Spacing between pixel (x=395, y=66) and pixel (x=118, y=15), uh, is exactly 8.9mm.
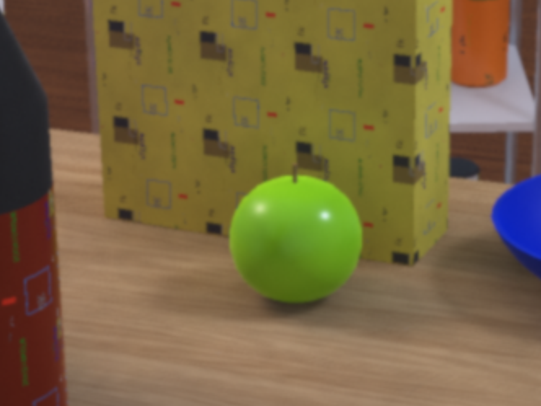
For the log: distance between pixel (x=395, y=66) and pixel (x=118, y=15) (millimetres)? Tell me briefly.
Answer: About 165mm, going by the photo. Is 8.9mm a typo?
